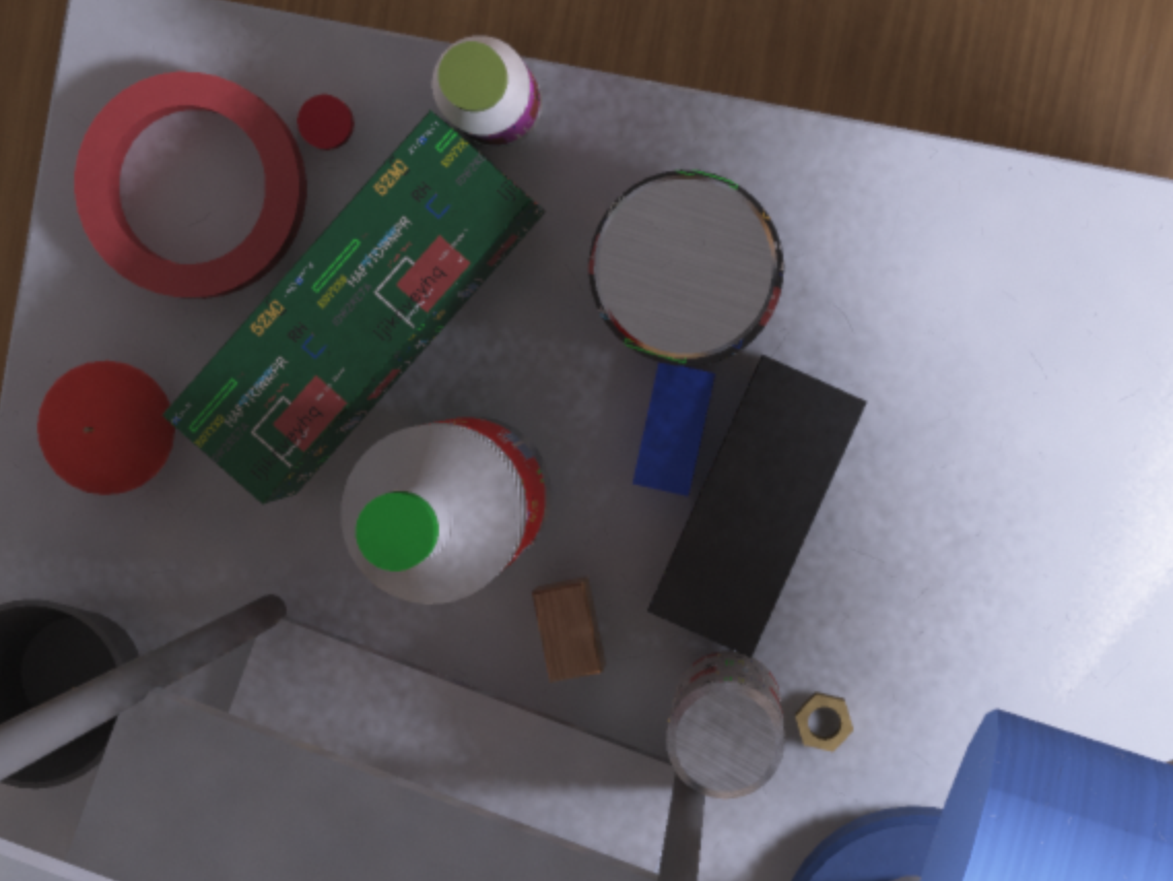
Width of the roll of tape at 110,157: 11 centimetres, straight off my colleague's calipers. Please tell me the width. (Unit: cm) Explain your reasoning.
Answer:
True span ≈ 11.0 cm (from the question)
There's nothing to calculate: the width is 11.0 cm.
